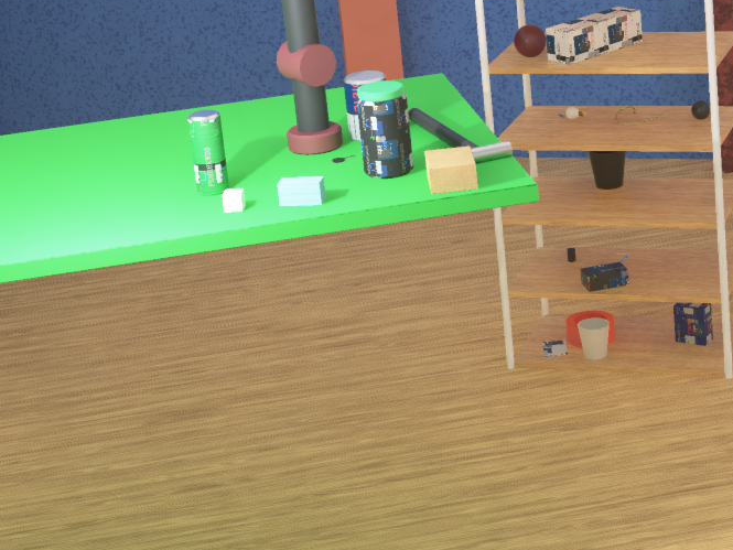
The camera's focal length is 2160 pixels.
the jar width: 0.08 m.
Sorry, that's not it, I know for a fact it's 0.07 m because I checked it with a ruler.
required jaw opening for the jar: 0.07 m.
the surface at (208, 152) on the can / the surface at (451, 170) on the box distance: 0.36 m.
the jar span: 0.14 m.
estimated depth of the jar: 3.1 m.
